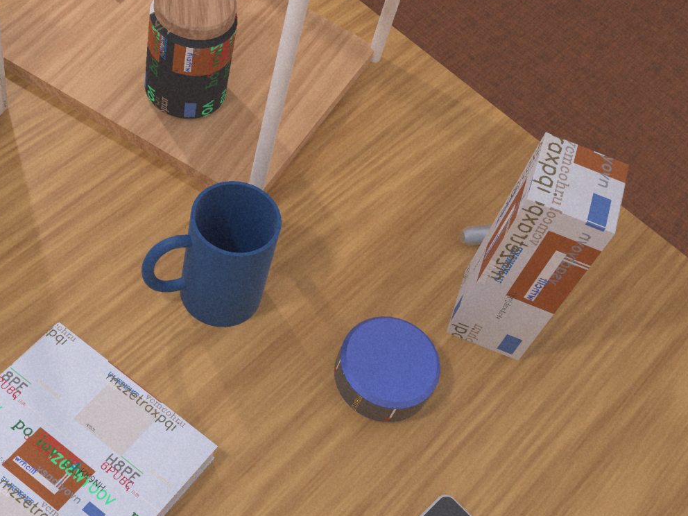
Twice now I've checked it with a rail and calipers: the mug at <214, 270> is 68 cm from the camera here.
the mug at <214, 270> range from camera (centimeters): 68
